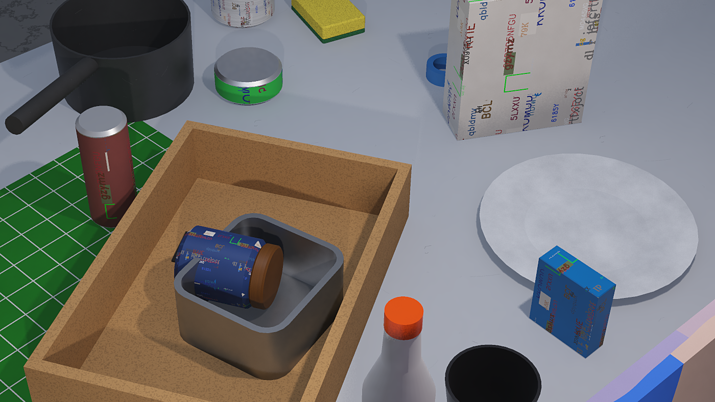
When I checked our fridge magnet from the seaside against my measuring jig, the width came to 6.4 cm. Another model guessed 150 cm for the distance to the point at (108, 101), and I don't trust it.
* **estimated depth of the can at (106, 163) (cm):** 125.6
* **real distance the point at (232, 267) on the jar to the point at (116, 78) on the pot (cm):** 35.6
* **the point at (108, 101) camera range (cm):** 144.2
